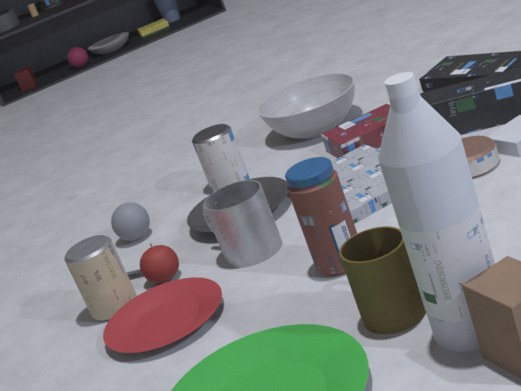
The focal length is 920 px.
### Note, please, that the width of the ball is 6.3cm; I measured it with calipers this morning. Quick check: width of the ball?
6.3cm

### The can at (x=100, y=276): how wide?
~7cm

